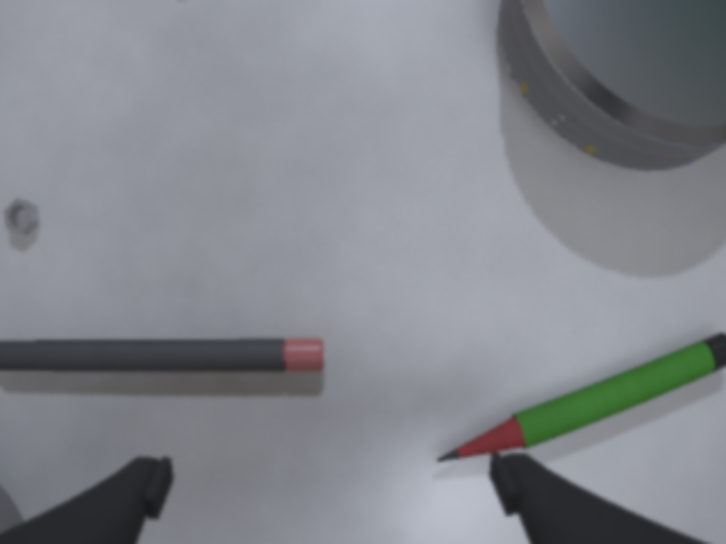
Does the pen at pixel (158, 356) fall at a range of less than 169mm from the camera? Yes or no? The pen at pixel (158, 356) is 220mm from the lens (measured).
no
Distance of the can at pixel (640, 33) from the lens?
Along the camera's viewing axis, the can at pixel (640, 33) is 202mm out.
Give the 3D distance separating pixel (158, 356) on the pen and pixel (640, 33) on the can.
As the crow flies, pixel (158, 356) on the pen to pixel (640, 33) on the can is 205mm.
